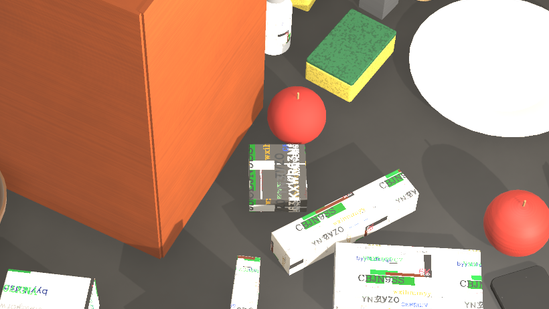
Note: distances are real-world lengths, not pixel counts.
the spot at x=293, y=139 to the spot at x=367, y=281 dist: 0.22m
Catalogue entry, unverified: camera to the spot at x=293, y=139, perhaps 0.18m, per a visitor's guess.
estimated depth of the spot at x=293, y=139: 1.59m
